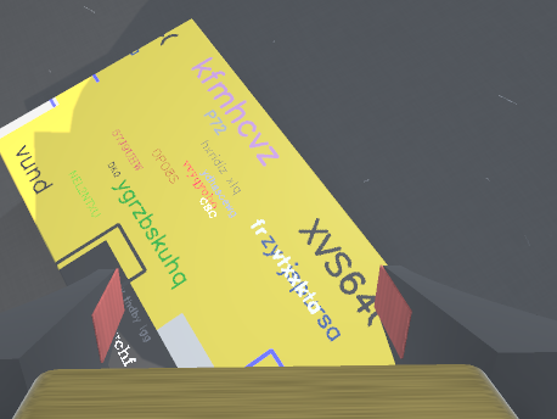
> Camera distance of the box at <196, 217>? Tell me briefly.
Approximately 18.6 cm.
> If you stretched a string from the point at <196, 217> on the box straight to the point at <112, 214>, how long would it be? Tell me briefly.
I'd say 4.1 cm.
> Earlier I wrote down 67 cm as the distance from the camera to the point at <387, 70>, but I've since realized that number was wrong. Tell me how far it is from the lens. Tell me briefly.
Around 29 cm.
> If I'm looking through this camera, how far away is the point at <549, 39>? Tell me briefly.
It's roughly 30.1 cm from the lens.
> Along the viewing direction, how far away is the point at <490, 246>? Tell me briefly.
25.4 cm.
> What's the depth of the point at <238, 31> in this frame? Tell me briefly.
Looks like 29.7 cm.
